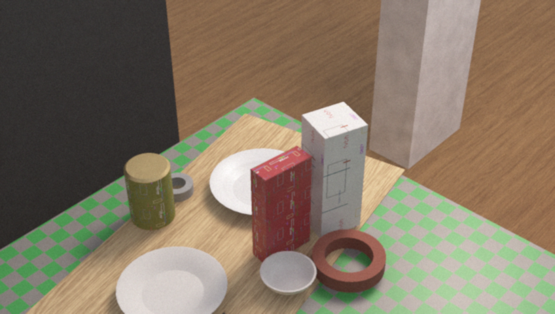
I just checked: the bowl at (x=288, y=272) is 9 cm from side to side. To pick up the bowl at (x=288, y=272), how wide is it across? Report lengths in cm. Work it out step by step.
Actual size = 9.0 cm, as given
There's nothing to calculate: the width is 9.0 cm.
